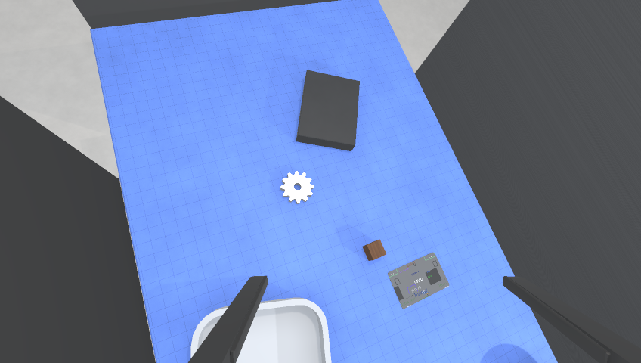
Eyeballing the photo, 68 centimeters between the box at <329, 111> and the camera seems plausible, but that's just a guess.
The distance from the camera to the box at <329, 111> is 47.5 centimeters.
